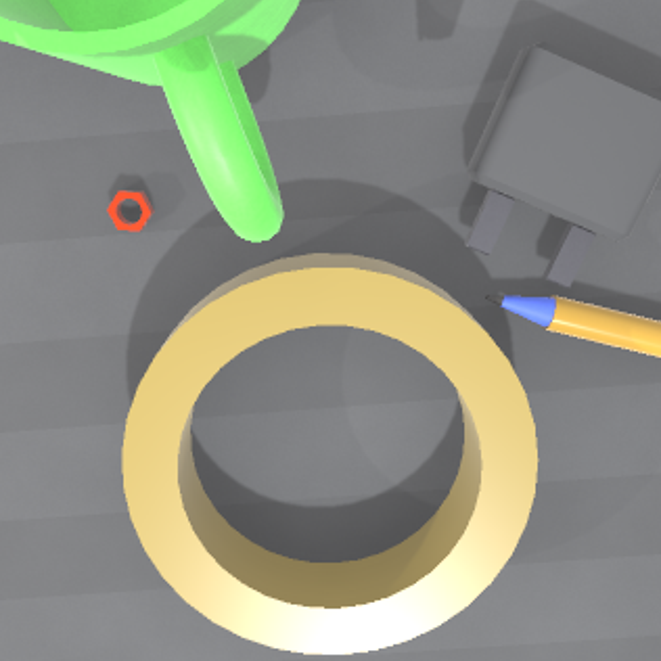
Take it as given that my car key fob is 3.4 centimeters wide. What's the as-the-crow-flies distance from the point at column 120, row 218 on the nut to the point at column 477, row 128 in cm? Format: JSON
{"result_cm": 9.3}
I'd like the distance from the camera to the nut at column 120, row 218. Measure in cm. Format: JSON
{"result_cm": 21.3}
